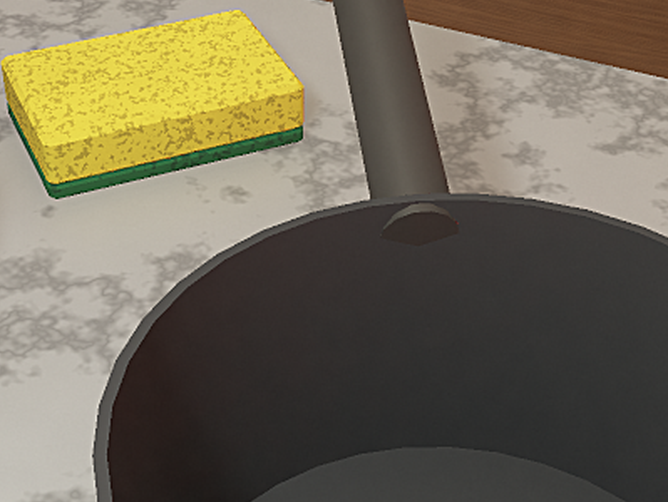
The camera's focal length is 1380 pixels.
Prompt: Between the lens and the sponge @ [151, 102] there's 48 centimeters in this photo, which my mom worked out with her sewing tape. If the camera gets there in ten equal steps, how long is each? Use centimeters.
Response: 4.8

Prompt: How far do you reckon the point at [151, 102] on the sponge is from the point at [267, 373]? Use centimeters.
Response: 16.6

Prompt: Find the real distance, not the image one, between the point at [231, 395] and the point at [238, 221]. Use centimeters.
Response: 13.8

